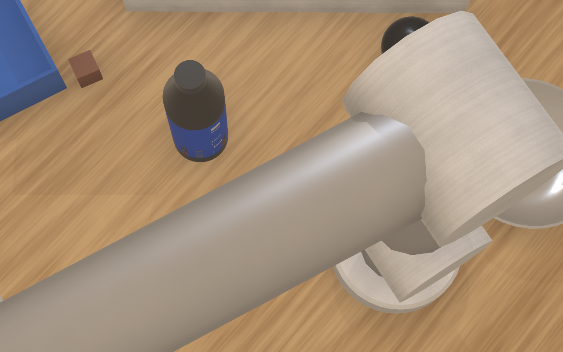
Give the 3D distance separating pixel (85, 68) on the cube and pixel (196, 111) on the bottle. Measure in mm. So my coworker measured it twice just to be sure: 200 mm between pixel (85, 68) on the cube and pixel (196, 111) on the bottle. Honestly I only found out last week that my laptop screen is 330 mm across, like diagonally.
200
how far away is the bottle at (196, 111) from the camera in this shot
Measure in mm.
920
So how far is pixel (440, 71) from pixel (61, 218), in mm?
580
